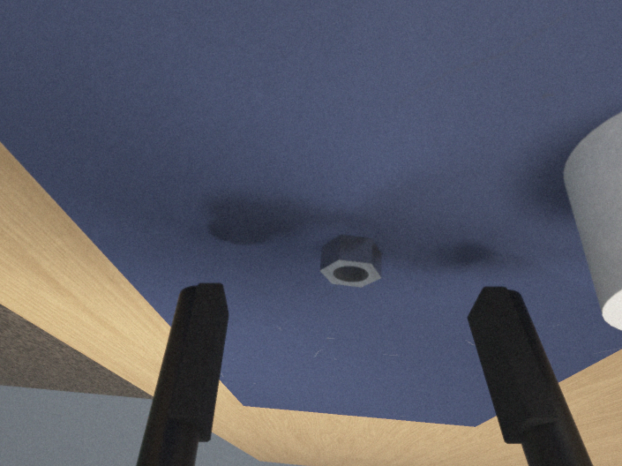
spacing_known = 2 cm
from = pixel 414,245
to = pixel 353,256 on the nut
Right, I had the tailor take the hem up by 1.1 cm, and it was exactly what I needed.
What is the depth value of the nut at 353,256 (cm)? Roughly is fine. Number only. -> 12
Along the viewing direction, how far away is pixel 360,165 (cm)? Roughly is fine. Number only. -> 10
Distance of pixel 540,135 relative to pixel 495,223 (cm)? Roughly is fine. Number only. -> 3
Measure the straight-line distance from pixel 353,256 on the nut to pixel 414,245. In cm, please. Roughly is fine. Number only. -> 2
